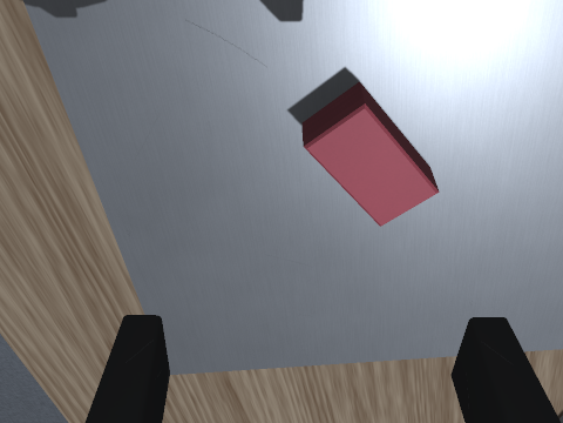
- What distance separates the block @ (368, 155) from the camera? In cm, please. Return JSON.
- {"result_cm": 20}
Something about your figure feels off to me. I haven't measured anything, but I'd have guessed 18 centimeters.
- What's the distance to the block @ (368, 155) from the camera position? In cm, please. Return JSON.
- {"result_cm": 20}
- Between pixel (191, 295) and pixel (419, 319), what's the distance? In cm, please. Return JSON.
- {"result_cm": 11}
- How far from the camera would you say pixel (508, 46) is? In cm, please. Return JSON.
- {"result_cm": 20}
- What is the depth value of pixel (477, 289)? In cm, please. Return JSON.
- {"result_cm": 27}
